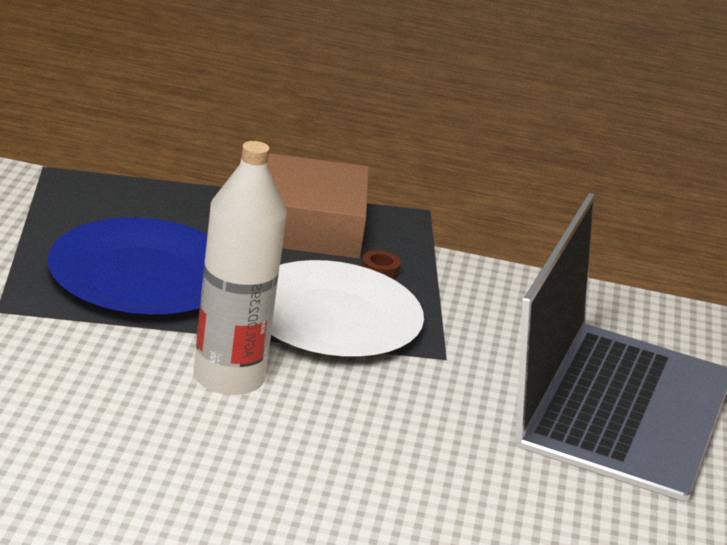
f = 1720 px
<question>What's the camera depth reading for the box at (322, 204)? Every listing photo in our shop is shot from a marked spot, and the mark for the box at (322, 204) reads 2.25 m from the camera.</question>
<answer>2.25 m</answer>
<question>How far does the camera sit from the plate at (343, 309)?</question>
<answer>2.14 m</answer>
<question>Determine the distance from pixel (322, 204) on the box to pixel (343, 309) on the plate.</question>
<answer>0.17 m</answer>
